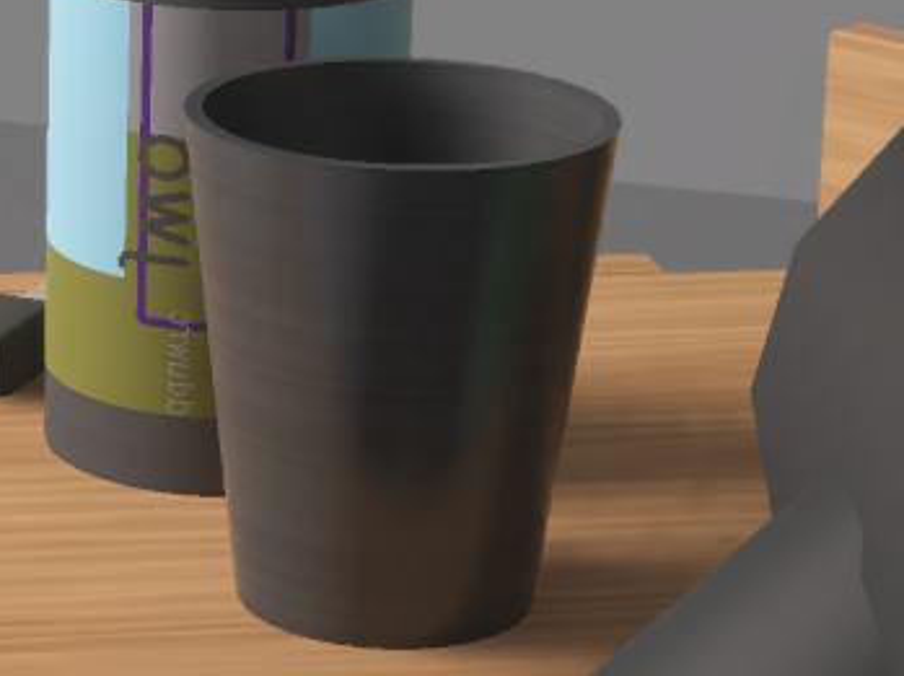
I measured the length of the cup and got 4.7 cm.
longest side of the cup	4.7 cm.
